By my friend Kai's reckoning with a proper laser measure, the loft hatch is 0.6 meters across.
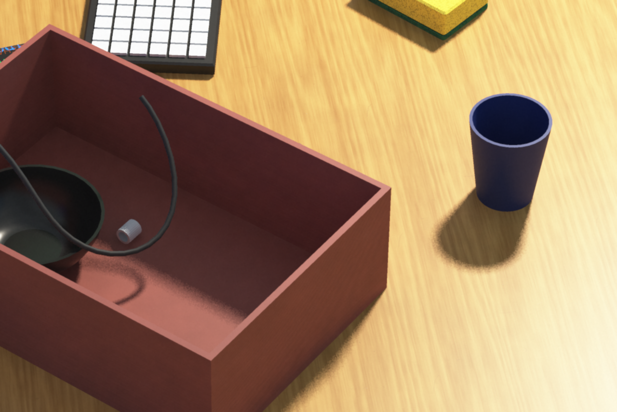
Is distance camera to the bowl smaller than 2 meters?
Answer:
no
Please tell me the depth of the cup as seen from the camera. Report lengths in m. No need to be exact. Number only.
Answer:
2.5
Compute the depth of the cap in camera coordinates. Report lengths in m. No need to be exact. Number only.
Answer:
2.6
